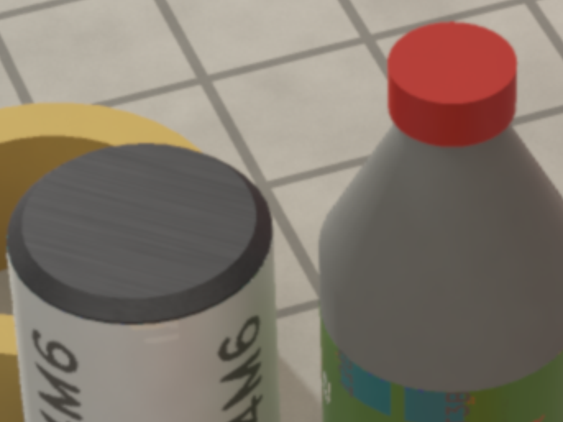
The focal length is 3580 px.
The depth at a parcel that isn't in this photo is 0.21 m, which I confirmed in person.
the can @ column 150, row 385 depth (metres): 0.88
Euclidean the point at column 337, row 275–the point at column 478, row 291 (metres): 0.04
